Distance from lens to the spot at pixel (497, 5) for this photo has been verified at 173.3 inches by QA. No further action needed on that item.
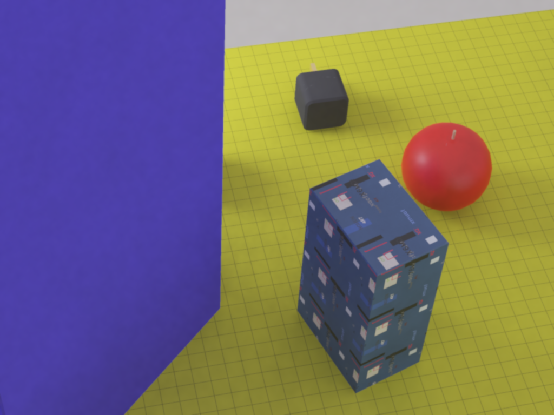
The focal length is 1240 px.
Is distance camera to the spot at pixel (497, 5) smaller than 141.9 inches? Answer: no
